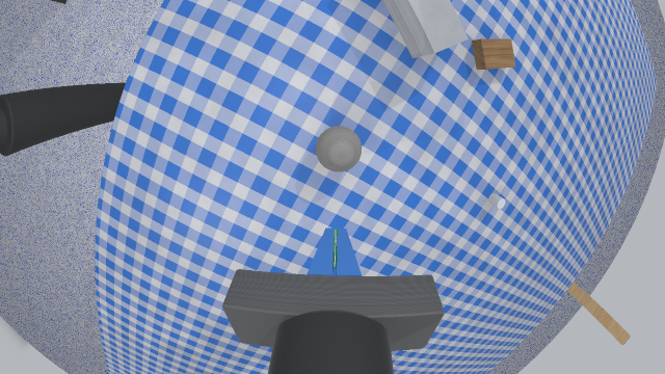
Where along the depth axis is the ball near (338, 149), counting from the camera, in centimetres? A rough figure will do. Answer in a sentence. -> The camera is separated from the ball near (338, 149) by 20 cm.
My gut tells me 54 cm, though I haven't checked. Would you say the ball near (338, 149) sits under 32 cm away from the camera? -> yes
